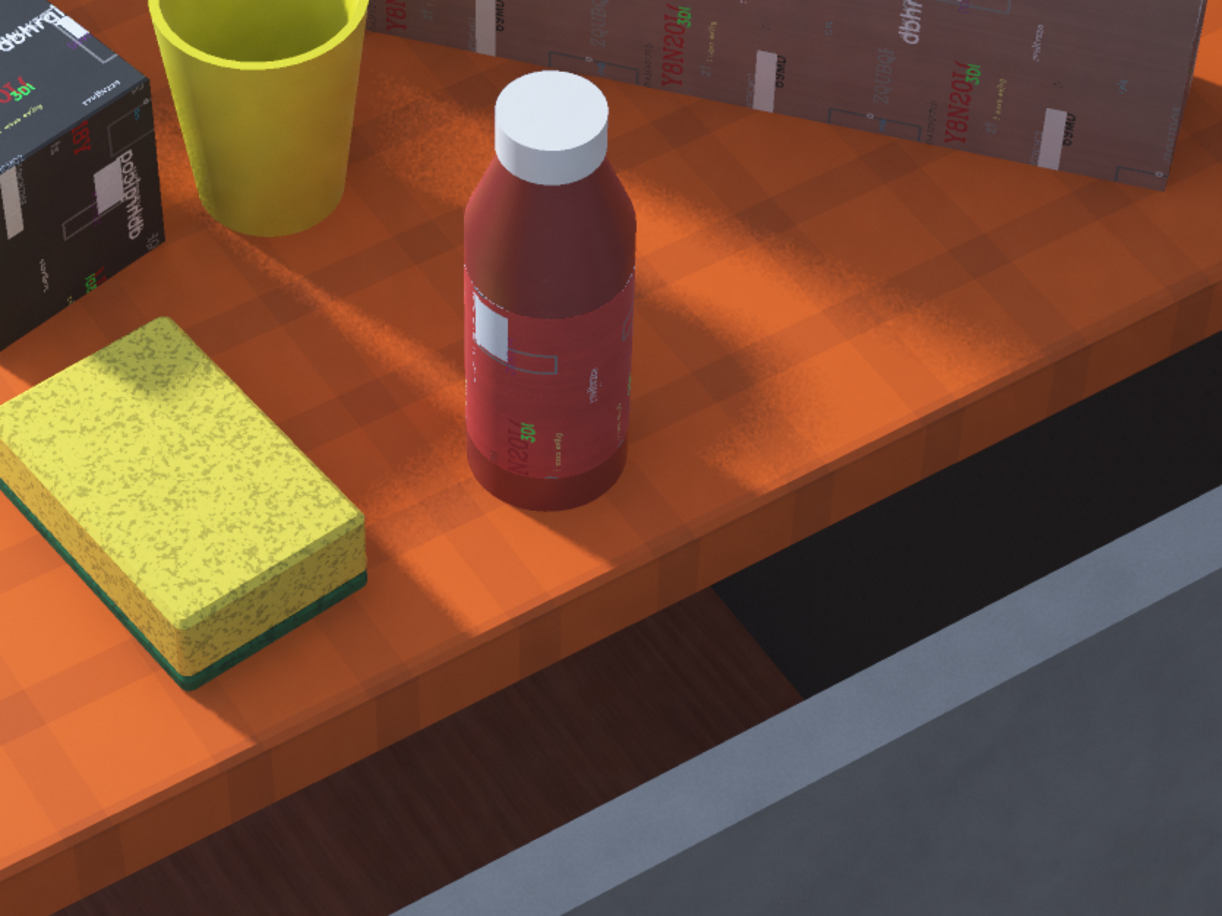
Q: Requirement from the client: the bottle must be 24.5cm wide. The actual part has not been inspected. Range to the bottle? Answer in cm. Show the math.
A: Actual size ≈ 4.6 cm
Edge pixels: (464, 291), (632, 291)
Size in pixels = 632 - 464 = 168 px
Focal length ≈ 3810 px
Distance = focal length * actual size / size in pixels = 3810 * 4.6 / 168 = 104.3 cm
